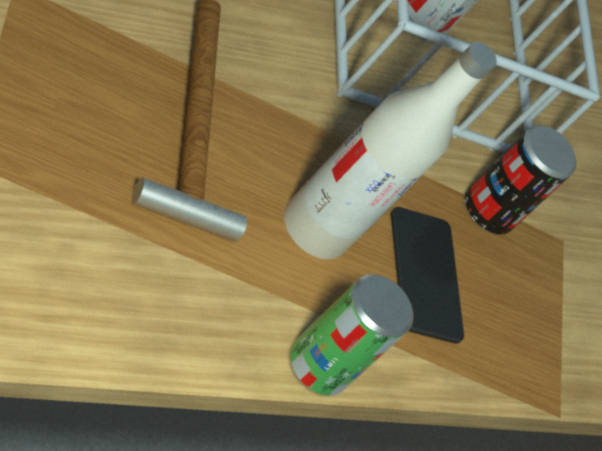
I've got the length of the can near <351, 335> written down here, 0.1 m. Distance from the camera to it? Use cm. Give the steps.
Actual size = 10.0 cm (given)
Endpoints: (303, 382), (400, 288)
Apparent size = √((400 - 303)² + (382 - 288)²) = 135 px
Focal length ≈ 2100 px
Distance = focal length × actual size / apparent size = 2100 × 10.0 / 135 = 155.6 cm
